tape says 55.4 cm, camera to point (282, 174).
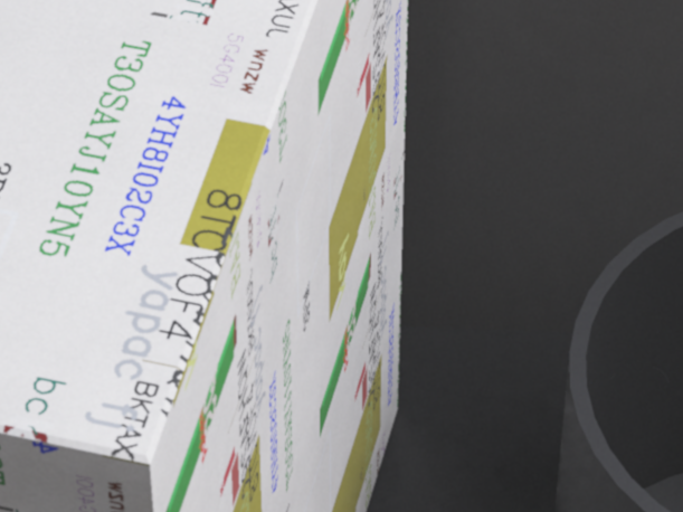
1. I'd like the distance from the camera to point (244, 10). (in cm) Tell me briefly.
The camera is 55.2 cm from point (244, 10).
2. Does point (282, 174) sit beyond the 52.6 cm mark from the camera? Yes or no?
yes
